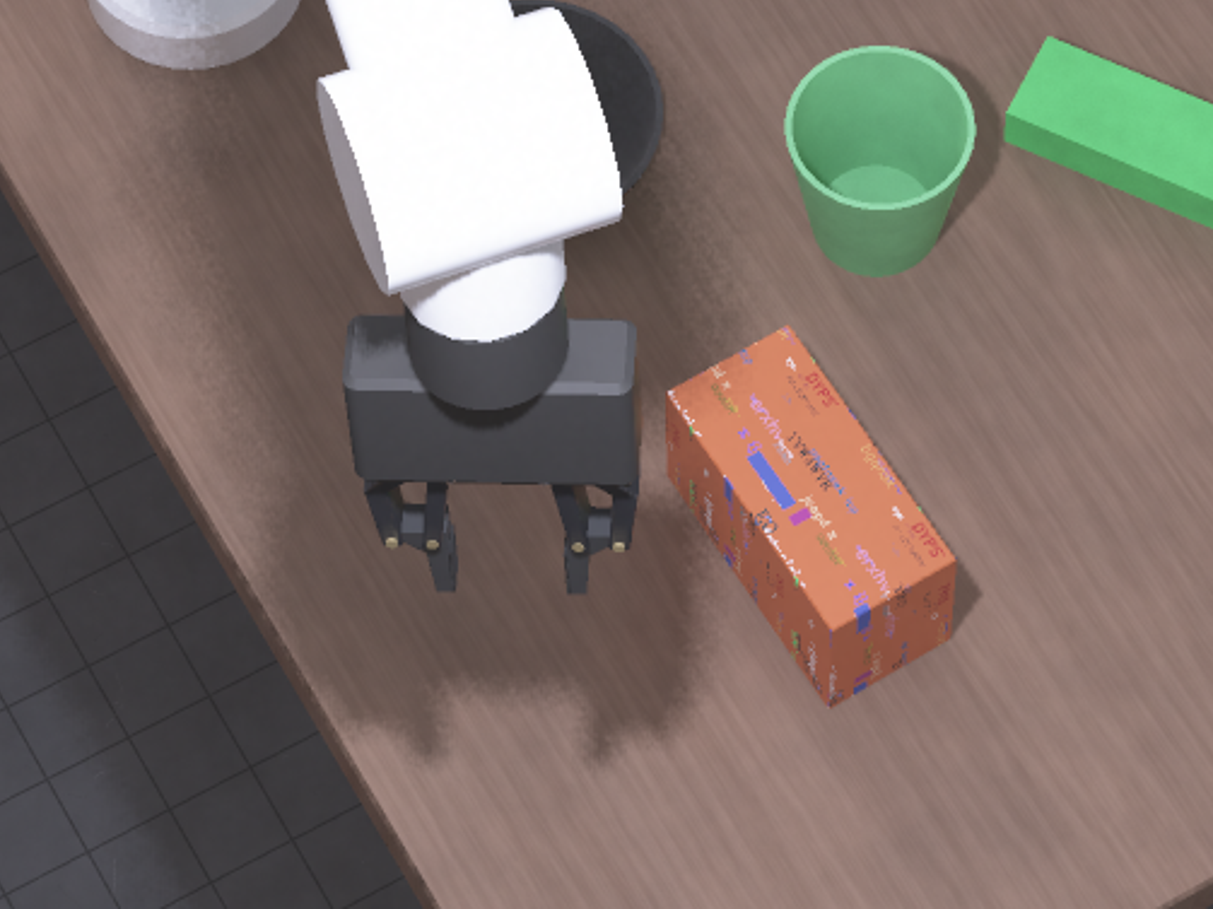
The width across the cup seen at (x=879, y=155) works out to 8 cm.
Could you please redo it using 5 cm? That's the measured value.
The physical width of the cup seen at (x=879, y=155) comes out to 5 cm.
